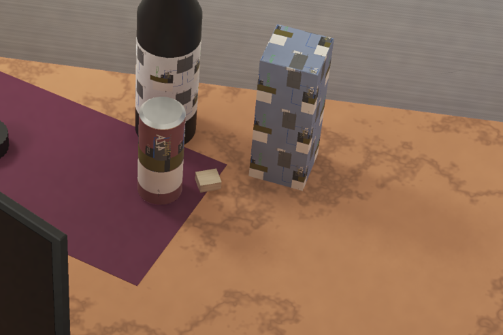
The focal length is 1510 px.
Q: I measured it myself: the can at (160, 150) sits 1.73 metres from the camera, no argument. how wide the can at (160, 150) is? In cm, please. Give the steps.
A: Depth ≈ 173.0 cm (given)
Edges: (138, 150), (183, 151)
Apparent span = √((183 − 138)² + (151 − 150)²) = 45 px
Real span = depth × apparent span ÷ focal length = 173.0 × 45 ÷ 1510 = 5.2 cm
